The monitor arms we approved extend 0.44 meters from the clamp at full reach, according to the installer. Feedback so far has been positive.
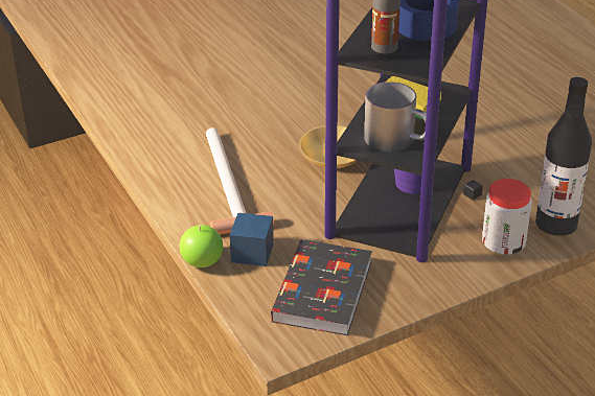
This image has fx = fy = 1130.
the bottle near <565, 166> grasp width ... 0.07 meters
